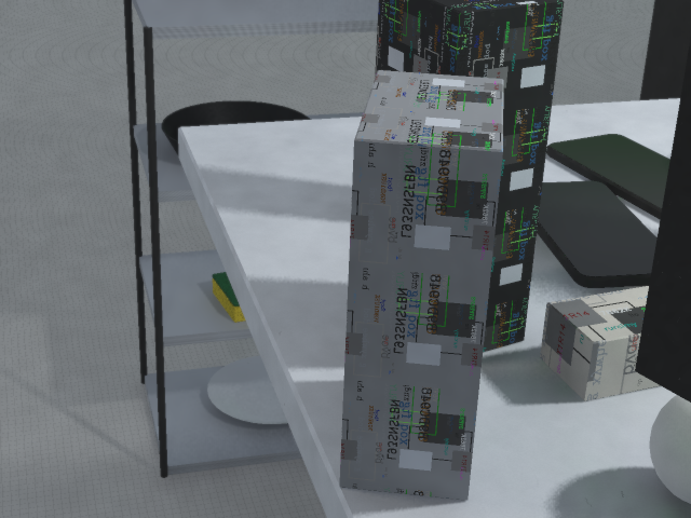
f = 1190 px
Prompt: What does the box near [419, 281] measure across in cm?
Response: About 5.9 centimetres.

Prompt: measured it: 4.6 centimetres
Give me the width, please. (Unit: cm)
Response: 4.6 centimetres.

